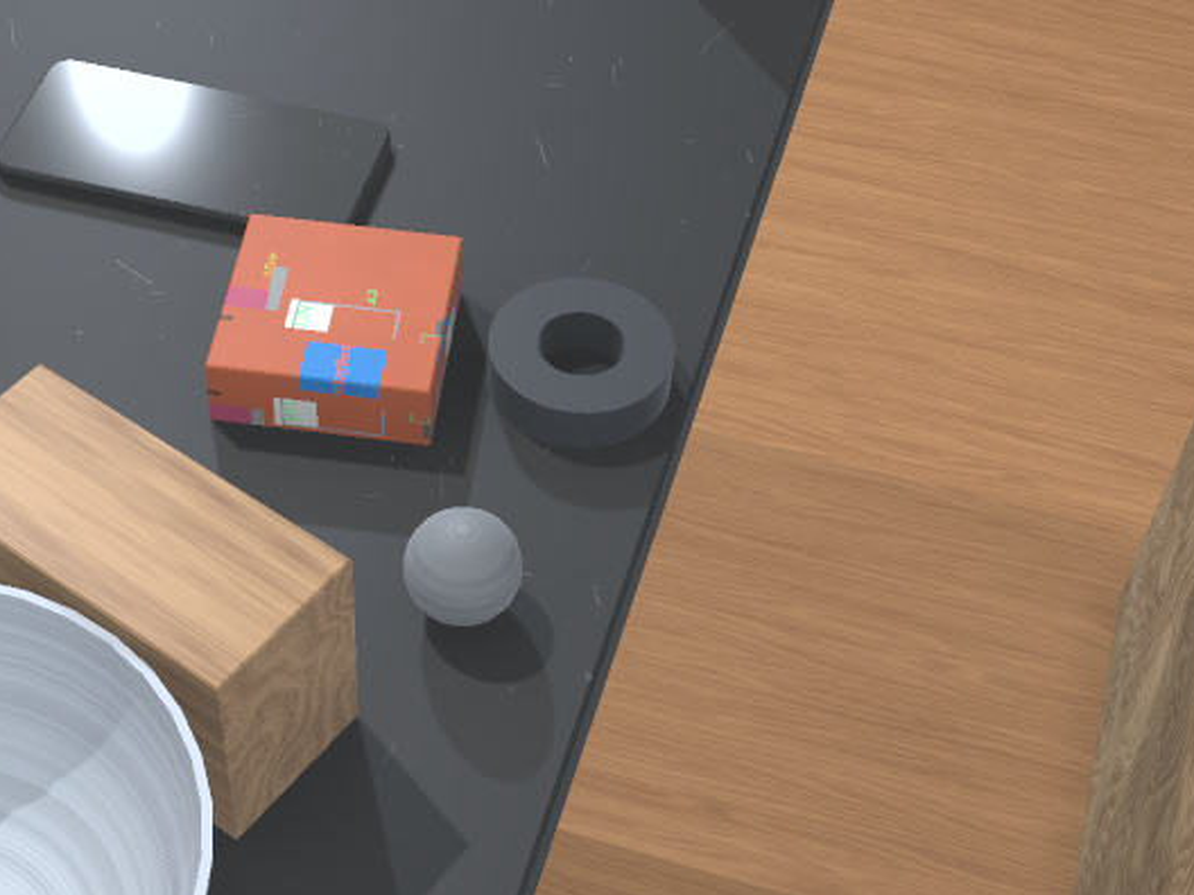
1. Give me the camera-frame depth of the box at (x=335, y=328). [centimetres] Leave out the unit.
76.9
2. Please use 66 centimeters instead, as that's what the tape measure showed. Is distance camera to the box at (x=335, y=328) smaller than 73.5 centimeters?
Yes.
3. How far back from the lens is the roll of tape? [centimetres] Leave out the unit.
65.5
